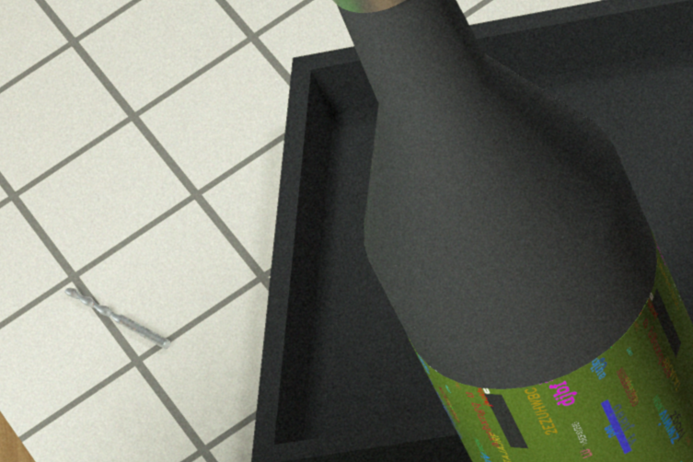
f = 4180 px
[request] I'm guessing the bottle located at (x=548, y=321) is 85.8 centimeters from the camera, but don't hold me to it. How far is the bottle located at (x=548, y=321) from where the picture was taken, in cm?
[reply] 115.6 centimeters.
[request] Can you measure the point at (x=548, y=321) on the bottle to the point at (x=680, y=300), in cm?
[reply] 6.9 centimeters.
